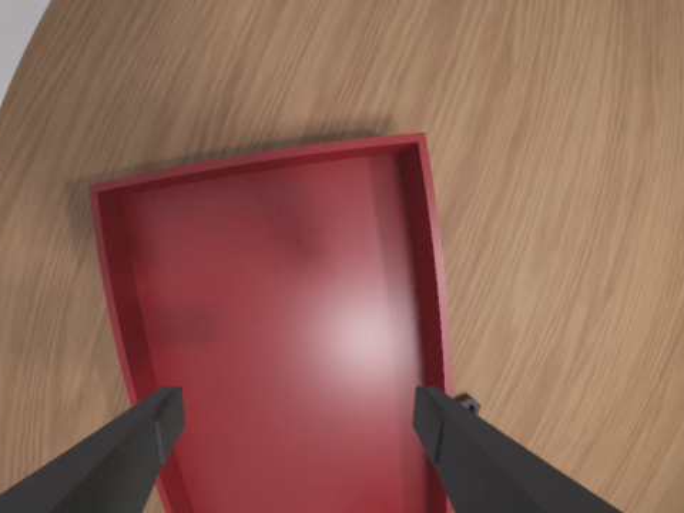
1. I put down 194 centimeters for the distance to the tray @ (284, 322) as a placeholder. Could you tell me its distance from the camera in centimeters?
The range from the camera to the tray @ (284, 322) is 26.3 cm.
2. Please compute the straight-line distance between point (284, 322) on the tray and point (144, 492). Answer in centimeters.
A string stretched from point (284, 322) on the tray to point (144, 492) would measure 16.9 cm.
